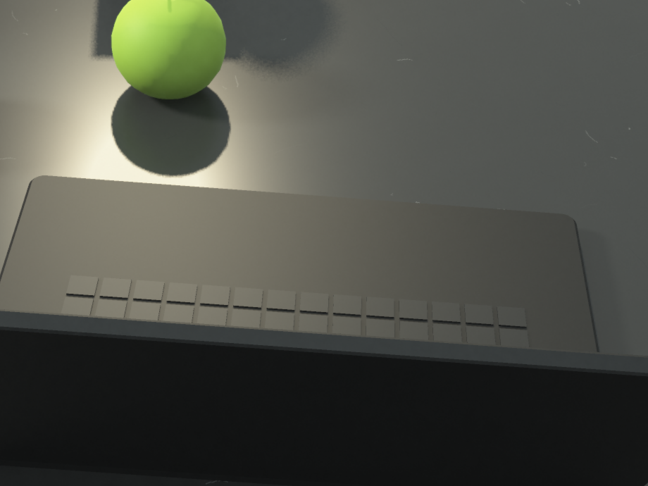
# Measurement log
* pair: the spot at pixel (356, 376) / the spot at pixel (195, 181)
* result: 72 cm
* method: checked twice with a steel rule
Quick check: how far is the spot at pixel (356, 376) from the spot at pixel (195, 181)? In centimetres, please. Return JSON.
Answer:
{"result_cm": 72}
